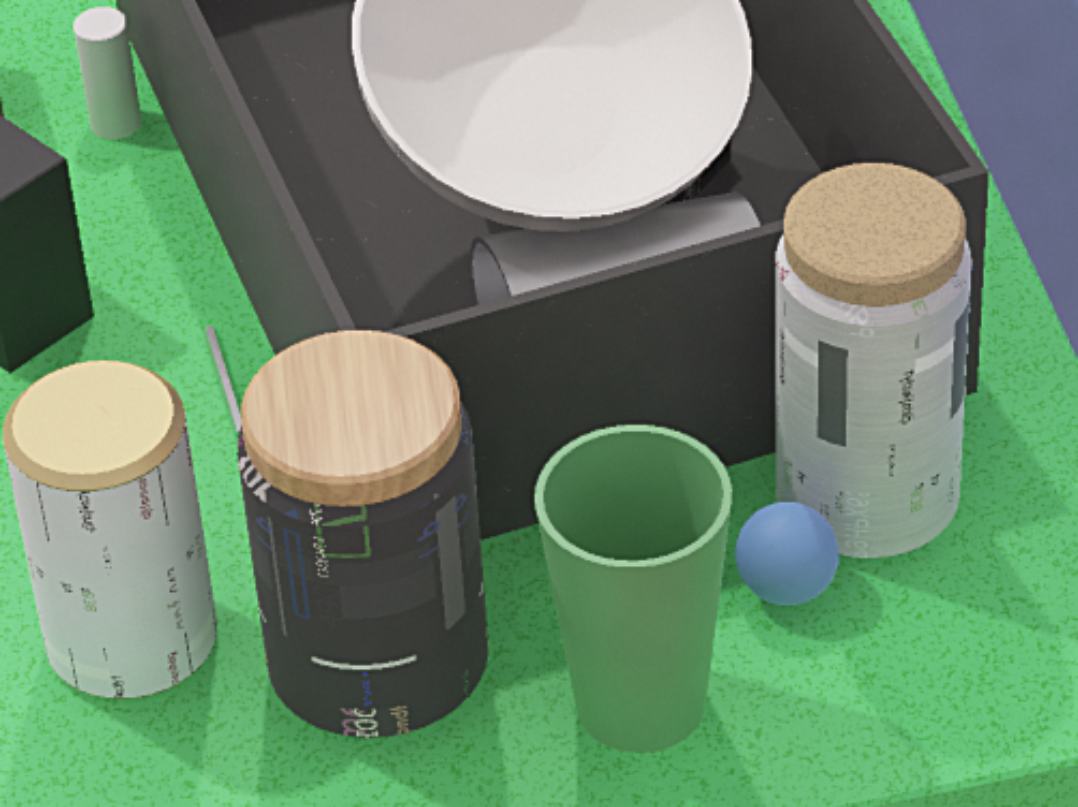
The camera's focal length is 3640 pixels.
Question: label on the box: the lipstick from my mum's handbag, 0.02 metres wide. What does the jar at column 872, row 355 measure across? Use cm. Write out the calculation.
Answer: Depth ≈ 137.4 cm
Edges: (776, 360), (965, 360)
Size in the image = 965 − 776 = 189 px
True size = depth × size in the image ÷ focal length = 137.4 × 189 ÷ 3640 = 7.1 cm
